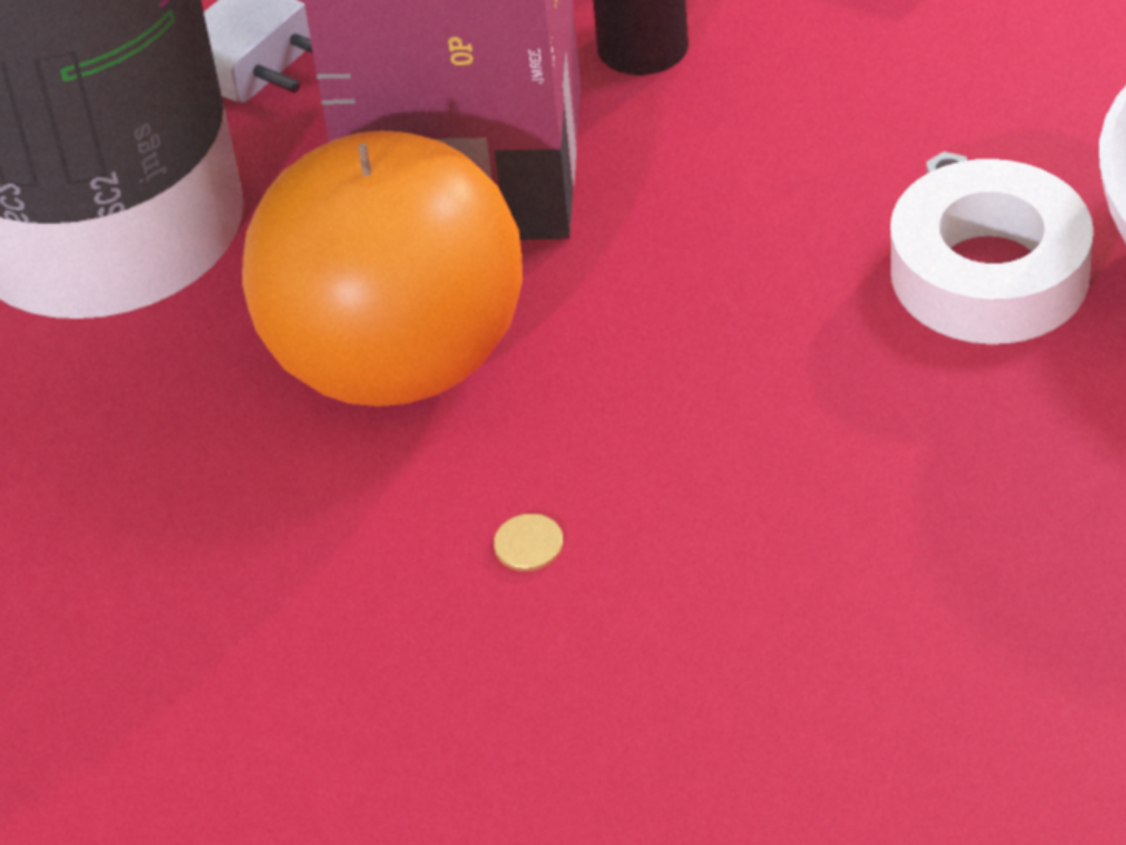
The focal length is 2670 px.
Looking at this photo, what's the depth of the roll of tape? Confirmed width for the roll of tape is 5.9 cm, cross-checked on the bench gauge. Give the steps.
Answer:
True size: about 5.9 cm (given)
Opposite edges: (891, 251), (1091, 251)
Size in pixels = 1091 - 891 = 200 px
Depth = focal length * true size / size in pixels = 2670 * 5.9 / 200 = 78.8 cm
